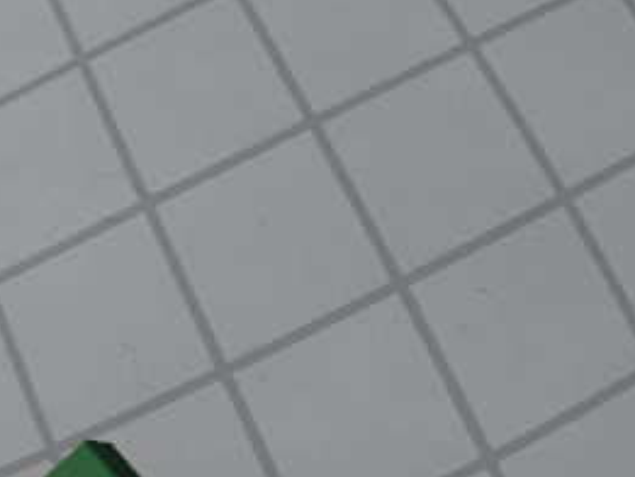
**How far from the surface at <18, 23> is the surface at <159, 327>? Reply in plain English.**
approx 120 mm

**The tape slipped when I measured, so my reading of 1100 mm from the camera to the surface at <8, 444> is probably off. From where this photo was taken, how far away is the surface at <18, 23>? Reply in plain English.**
The depth is 290 mm.

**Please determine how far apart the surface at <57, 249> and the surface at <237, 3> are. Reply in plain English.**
I'd say 100 mm.

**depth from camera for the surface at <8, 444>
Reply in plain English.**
Estimated at 253 mm.

